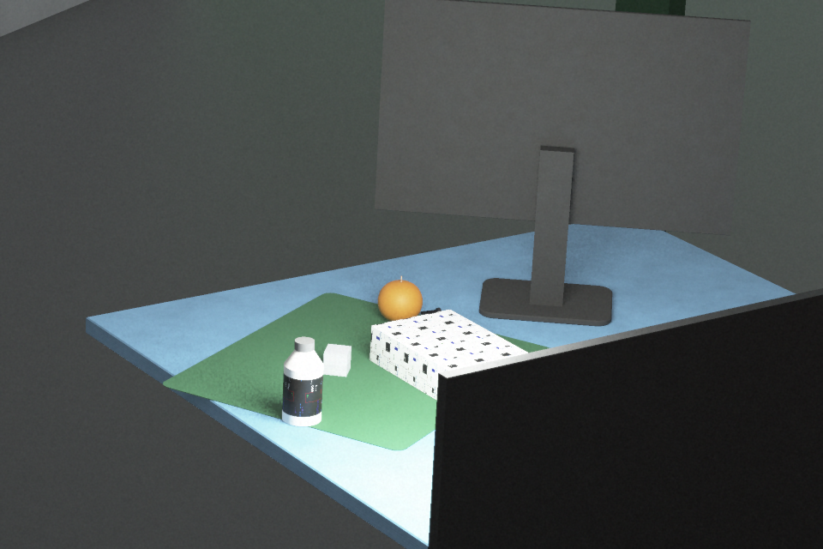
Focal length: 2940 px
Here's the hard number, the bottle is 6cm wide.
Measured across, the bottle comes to 6cm.
